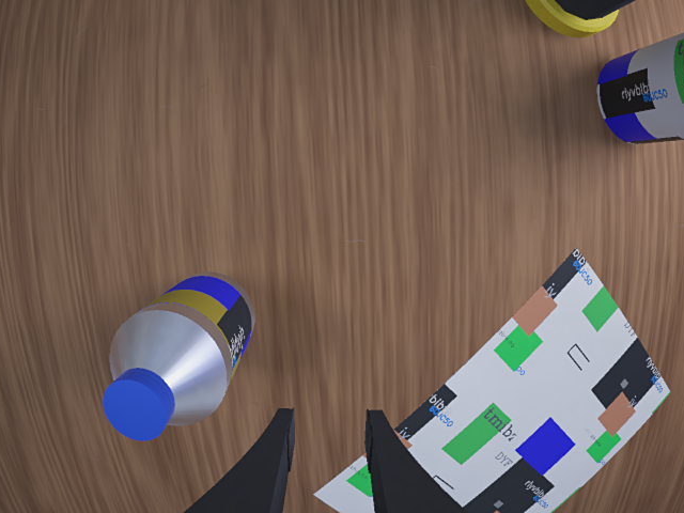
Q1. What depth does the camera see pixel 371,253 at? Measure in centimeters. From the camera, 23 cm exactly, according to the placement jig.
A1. 23 cm

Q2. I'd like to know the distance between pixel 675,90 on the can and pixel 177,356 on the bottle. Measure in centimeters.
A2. about 24.2 cm

